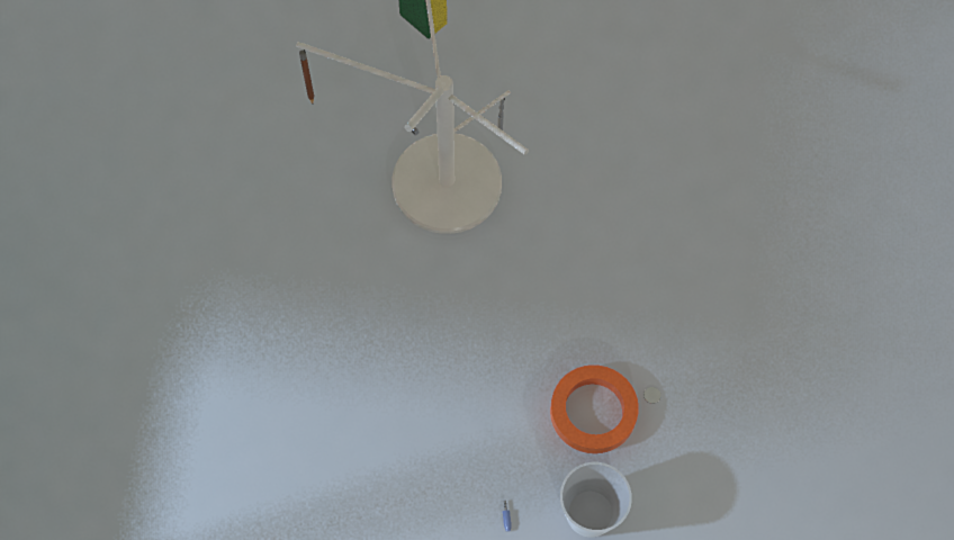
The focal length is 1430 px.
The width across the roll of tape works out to 0.11 m.
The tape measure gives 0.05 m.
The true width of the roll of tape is 0.05 m.
